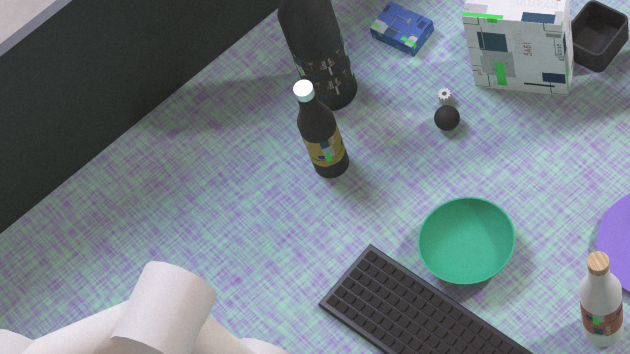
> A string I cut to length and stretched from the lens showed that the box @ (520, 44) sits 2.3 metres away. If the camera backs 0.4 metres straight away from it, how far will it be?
2.7 metres.
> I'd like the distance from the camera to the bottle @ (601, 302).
About 2.04 metres.
